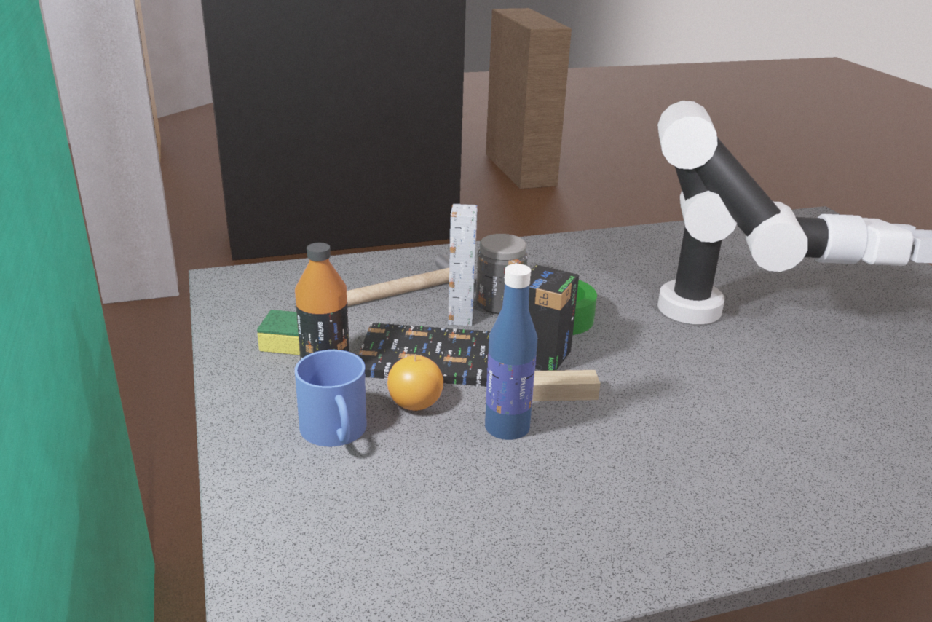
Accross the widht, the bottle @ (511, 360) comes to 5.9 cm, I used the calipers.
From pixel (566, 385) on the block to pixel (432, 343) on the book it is 22.3 cm.
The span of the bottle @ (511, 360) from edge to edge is 5.9 cm.
